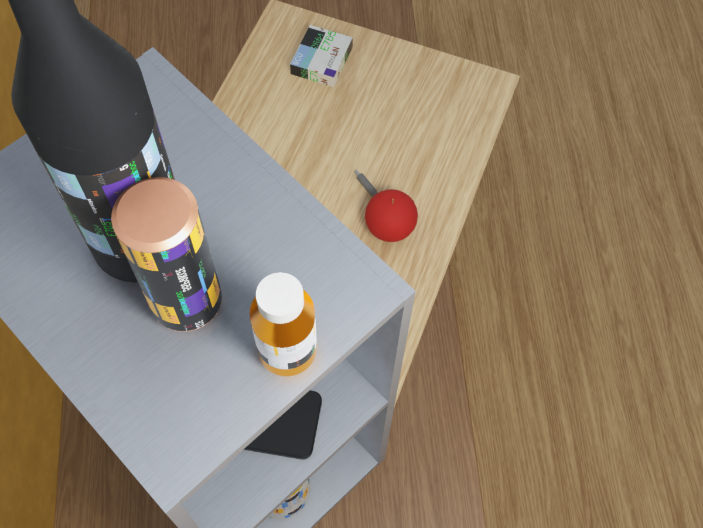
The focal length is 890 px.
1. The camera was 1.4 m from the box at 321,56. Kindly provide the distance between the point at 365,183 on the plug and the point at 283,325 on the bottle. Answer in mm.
751
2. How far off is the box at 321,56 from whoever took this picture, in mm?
1400
